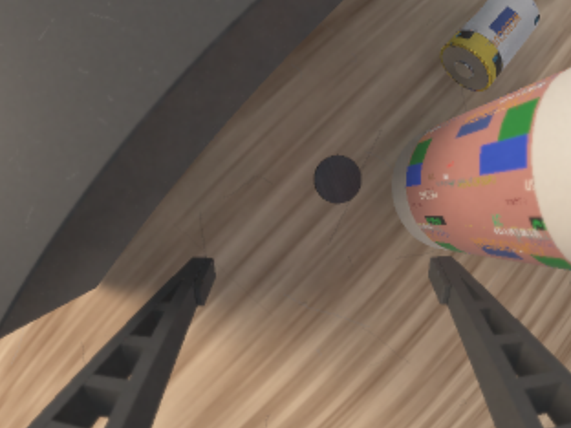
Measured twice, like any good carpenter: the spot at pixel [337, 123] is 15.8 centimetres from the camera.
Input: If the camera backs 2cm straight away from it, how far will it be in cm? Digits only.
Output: 17.8
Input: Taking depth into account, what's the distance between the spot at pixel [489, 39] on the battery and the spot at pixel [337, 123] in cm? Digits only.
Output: 7.2
